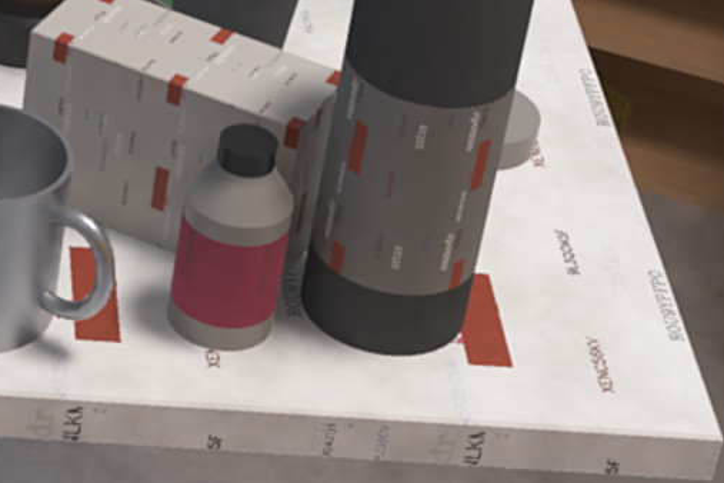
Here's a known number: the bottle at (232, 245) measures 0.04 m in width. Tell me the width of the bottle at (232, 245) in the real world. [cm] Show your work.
Real size = 4.0 cm (given)
Answer: 4.0 cm
